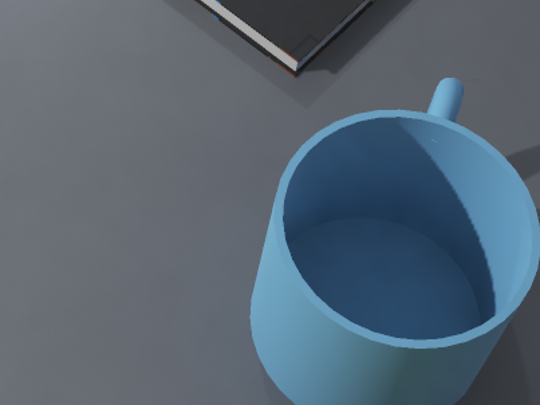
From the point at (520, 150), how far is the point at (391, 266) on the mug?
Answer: 8.2cm
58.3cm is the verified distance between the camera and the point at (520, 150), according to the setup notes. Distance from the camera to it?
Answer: 58.3cm
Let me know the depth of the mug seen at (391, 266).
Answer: 54.5cm
